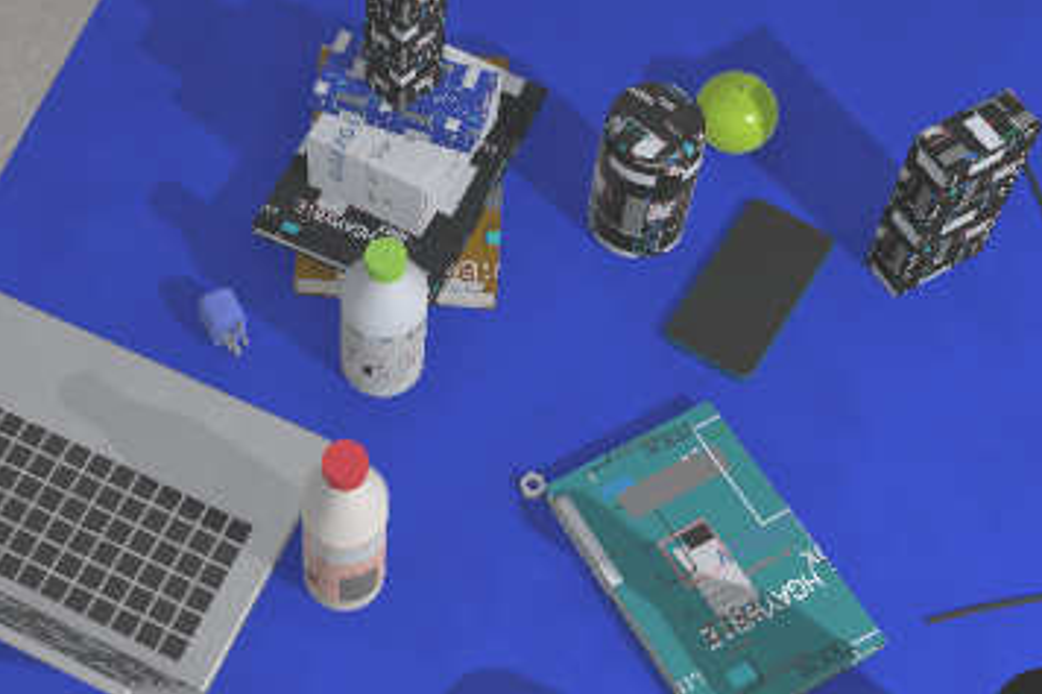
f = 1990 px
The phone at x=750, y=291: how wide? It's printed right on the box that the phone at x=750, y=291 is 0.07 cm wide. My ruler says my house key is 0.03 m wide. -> Roughly 0.07 m. The 0.07 cm figure must have the wrong number or unit.
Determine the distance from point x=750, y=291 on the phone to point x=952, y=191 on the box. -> 0.18 m.
